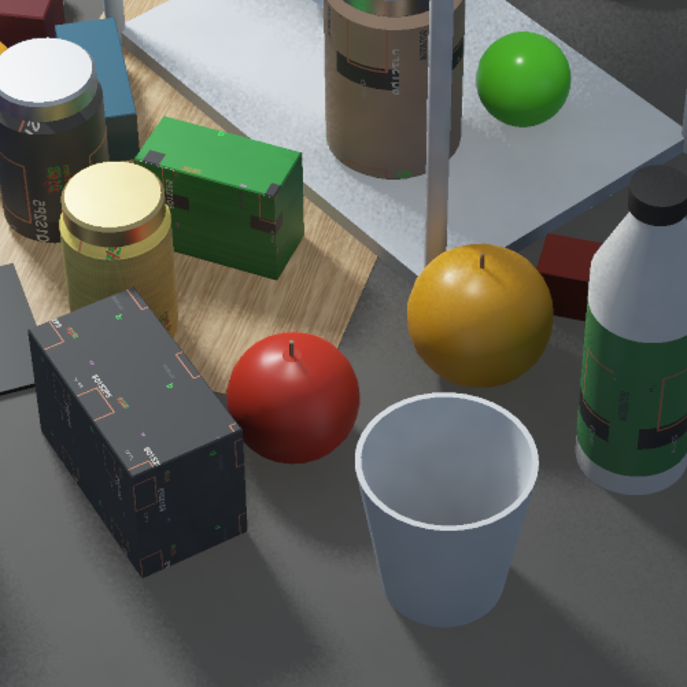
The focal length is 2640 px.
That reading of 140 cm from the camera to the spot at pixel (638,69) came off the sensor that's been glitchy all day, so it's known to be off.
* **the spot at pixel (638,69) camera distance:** 164 cm.
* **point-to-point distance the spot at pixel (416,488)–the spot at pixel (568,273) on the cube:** 18 cm.
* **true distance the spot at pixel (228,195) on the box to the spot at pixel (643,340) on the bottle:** 28 cm.
